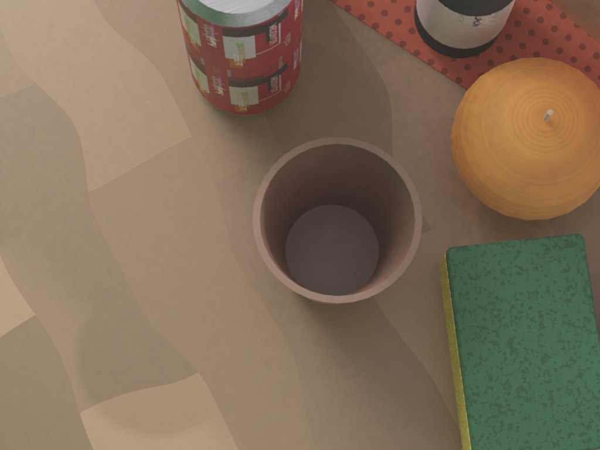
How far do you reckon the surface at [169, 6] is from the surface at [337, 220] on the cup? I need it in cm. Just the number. 13.5
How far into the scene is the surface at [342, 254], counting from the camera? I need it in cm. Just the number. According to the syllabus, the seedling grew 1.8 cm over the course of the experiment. 67.9
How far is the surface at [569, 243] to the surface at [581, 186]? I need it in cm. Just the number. 2.8
